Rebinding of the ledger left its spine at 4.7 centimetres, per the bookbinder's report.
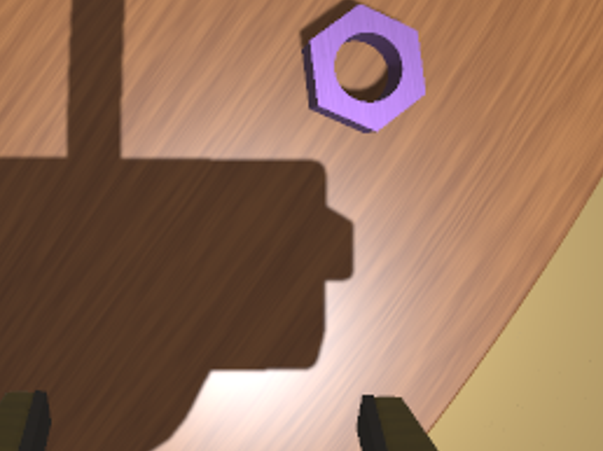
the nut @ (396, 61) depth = 26 centimetres.
